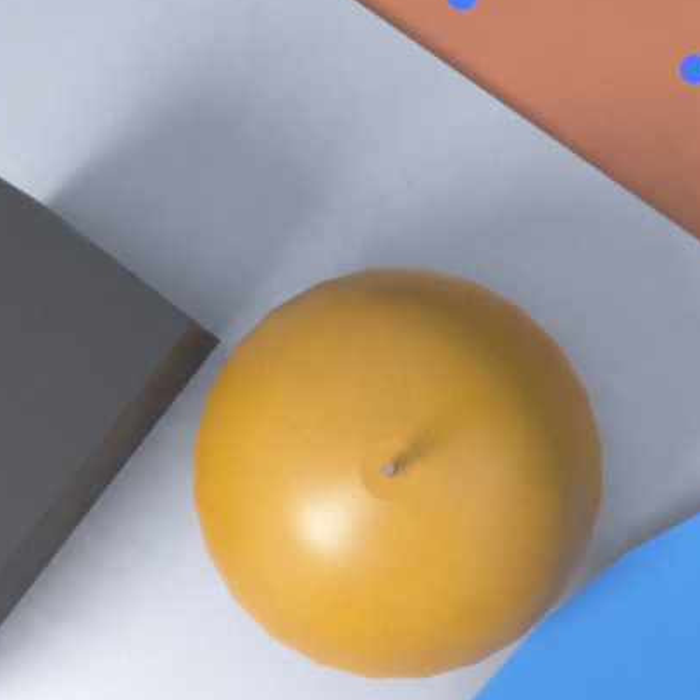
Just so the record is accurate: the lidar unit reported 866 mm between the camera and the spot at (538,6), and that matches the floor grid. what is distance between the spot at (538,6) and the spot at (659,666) 179 mm
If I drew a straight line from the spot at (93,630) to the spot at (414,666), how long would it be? 110 mm
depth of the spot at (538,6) 866 mm
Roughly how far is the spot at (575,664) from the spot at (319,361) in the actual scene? 114 mm
